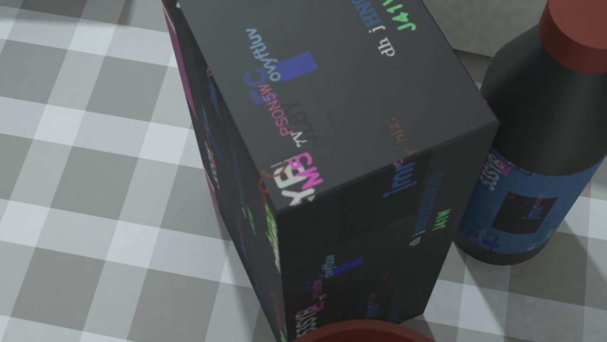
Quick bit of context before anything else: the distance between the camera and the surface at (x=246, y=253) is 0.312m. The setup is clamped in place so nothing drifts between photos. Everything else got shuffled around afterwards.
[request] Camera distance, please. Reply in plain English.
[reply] Relative to the camera, the surface at (x=246, y=253) sits at a depth of 0.312m.
